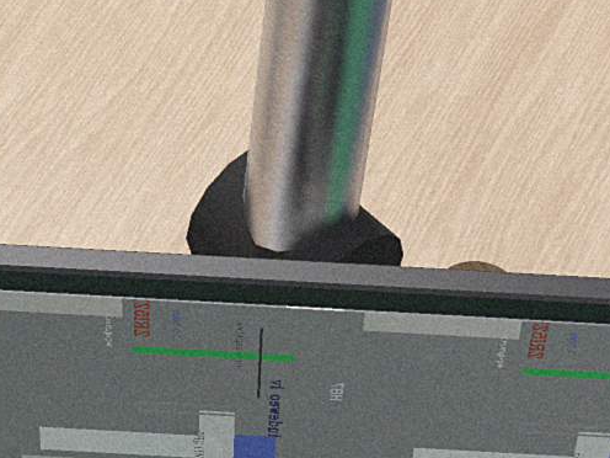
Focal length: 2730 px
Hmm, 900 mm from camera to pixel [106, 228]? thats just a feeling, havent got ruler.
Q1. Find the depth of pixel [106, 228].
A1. 1299 mm.

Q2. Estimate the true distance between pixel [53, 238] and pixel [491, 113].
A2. 228 mm.

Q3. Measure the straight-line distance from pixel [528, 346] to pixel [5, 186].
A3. 674 mm.

